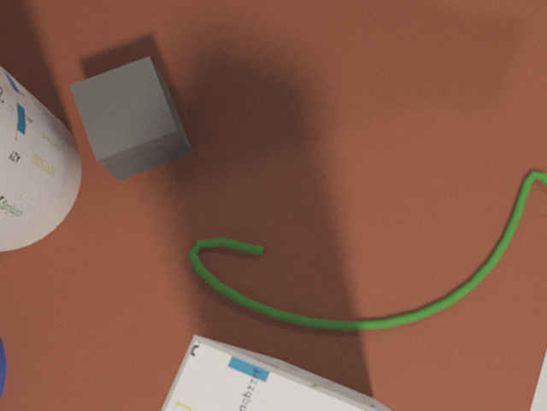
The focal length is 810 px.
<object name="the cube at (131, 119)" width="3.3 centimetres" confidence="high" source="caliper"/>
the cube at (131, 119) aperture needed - 3.3 centimetres
